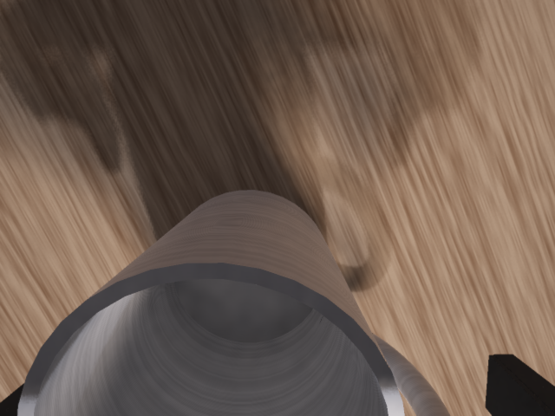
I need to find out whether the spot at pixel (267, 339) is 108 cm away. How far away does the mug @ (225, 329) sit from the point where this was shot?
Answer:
18 cm.
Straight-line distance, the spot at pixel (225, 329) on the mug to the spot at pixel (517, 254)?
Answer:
14 cm.
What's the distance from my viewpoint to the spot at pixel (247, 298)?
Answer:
18 cm.
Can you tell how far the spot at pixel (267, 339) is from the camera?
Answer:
18 cm.
